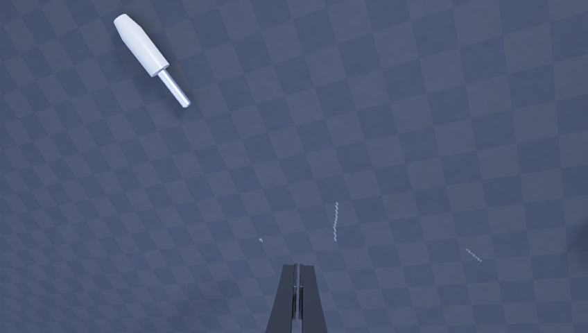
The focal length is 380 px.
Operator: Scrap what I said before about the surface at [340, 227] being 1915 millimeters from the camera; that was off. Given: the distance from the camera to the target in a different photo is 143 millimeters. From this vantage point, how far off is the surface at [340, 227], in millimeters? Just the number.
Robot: 179
